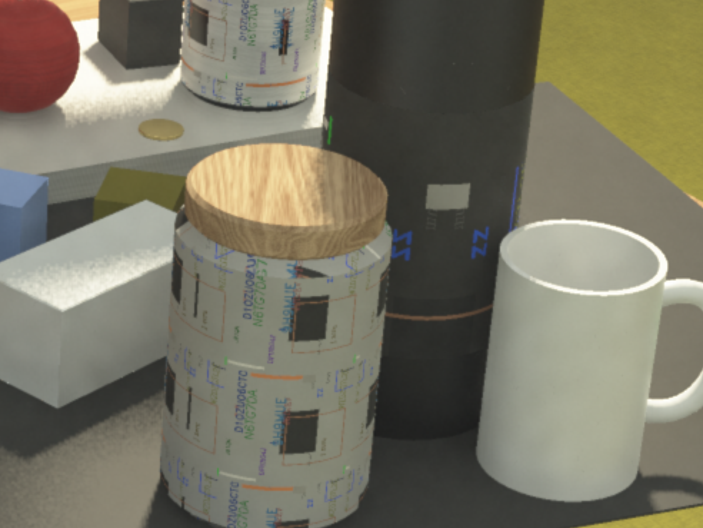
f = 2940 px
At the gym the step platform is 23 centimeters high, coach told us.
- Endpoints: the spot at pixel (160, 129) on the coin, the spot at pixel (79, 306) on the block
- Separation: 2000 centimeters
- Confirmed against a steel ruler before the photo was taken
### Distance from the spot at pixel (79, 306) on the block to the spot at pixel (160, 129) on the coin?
Roughly 25.6 centimeters. The 2000 centimeters figure must have the wrong number or unit.

